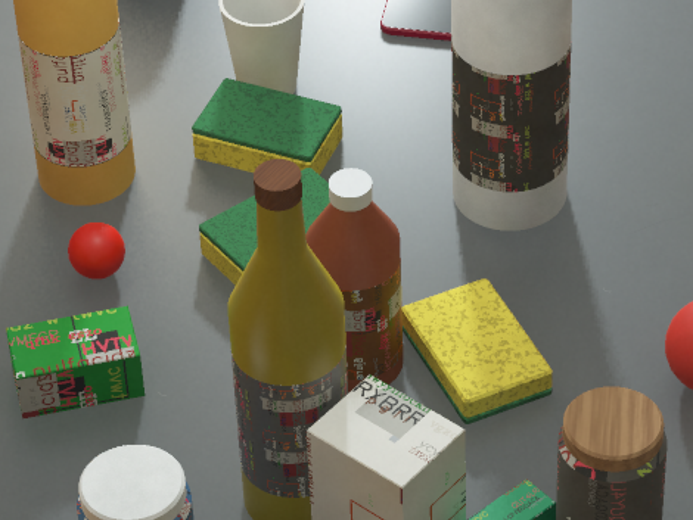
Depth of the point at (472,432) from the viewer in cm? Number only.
205
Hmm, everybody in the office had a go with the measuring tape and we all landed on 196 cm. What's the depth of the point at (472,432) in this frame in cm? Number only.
196
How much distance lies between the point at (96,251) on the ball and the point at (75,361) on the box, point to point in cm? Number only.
12
